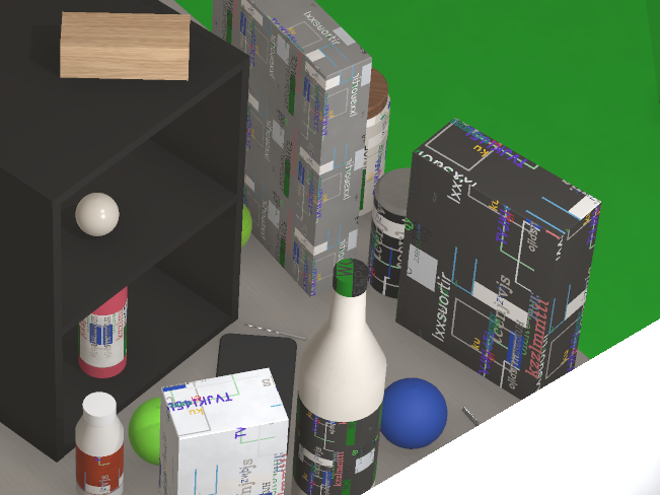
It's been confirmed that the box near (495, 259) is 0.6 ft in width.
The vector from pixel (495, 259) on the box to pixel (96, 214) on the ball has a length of 1.2 ft.
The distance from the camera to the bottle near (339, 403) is 9 ft.
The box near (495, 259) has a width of 0.6 ft.
